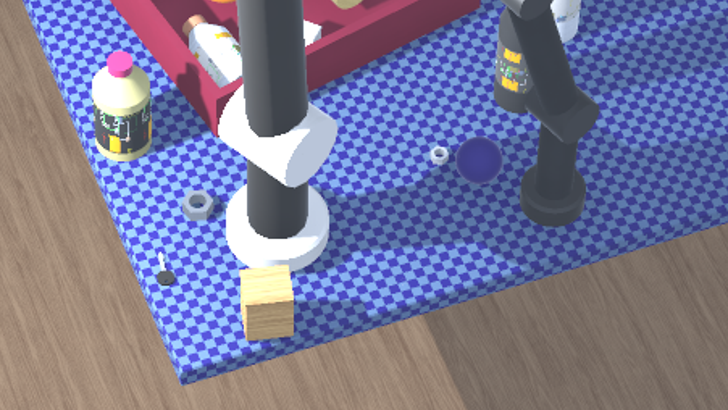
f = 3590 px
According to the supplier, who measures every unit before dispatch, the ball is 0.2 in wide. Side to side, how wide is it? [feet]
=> Roughly 0.2 feet. The 0.2 in figure must have the wrong number or unit.
